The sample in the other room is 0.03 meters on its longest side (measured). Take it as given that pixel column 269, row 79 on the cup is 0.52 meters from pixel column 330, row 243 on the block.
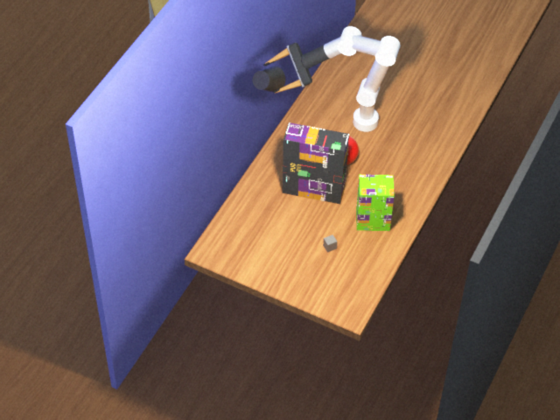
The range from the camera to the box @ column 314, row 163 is 3.31 meters.
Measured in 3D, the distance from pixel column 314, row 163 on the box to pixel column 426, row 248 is 1.18 meters.
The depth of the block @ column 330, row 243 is 3.29 meters.
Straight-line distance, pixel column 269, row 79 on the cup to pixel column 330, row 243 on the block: 0.52 meters.
